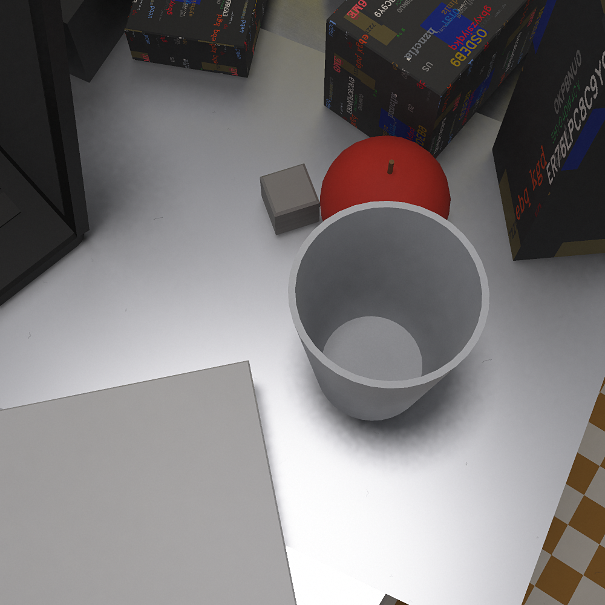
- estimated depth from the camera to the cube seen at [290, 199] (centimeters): 48.6
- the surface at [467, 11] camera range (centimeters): 46.3
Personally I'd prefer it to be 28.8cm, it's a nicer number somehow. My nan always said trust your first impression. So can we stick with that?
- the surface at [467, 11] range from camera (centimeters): 46.3
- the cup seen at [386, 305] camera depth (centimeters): 47.2
